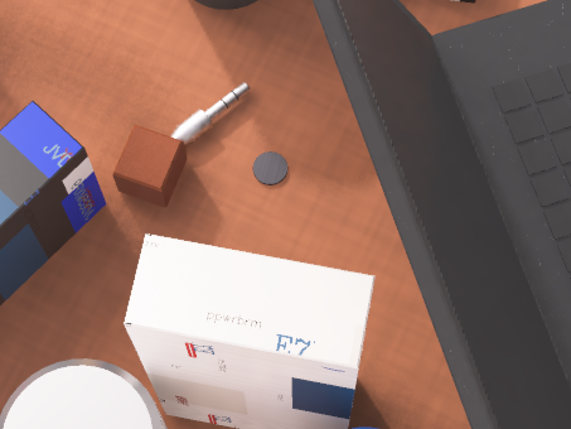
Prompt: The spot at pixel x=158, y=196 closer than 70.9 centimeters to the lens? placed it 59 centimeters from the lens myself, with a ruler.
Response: yes

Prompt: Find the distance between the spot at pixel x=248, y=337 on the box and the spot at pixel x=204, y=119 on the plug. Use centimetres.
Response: 19.1

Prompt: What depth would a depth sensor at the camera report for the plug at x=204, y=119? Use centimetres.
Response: 60.6

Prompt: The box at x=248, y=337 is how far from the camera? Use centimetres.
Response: 43.4

